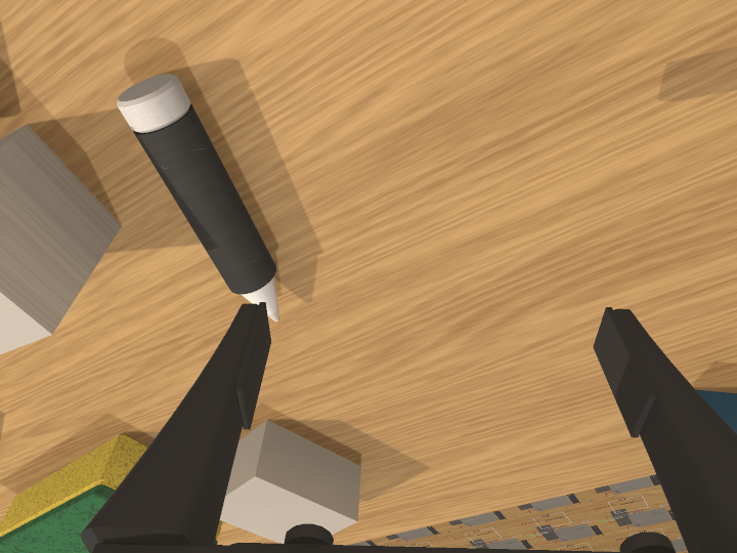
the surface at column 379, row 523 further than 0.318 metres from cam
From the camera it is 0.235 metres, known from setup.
no
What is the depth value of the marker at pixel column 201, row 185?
about 0.115 metres
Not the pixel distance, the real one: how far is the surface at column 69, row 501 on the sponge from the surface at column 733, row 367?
about 0.215 metres
